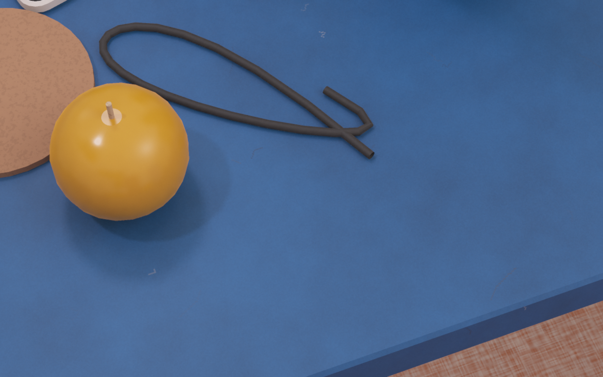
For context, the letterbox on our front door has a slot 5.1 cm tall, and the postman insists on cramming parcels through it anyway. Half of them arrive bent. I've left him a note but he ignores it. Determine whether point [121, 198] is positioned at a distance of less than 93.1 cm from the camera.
Yes.

